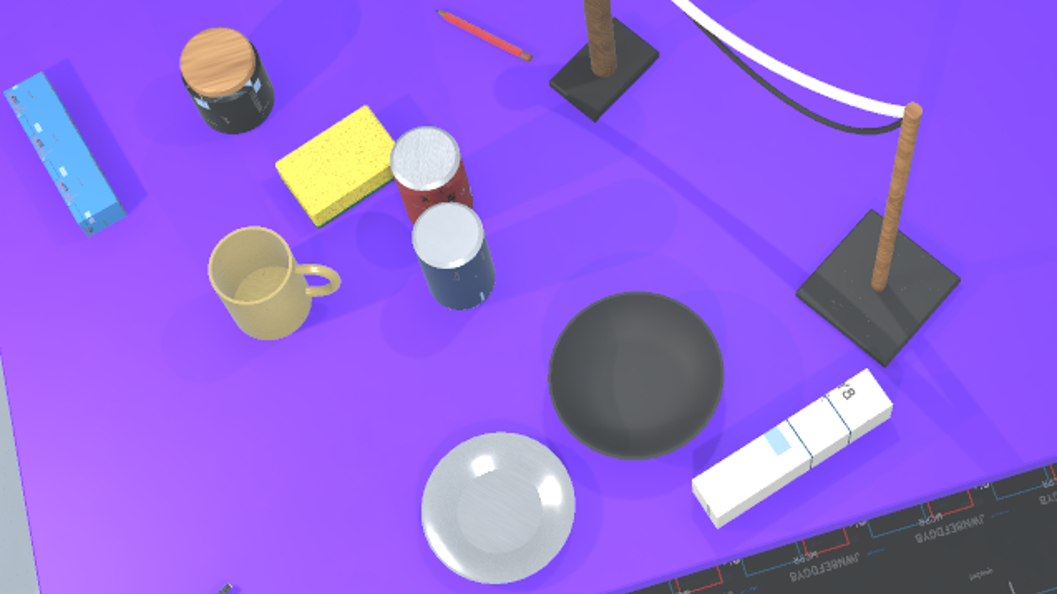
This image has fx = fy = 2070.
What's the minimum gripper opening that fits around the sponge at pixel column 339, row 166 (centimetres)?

Around 8 centimeters

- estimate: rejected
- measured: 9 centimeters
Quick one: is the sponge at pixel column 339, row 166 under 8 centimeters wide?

No

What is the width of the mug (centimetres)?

Around 13 centimeters

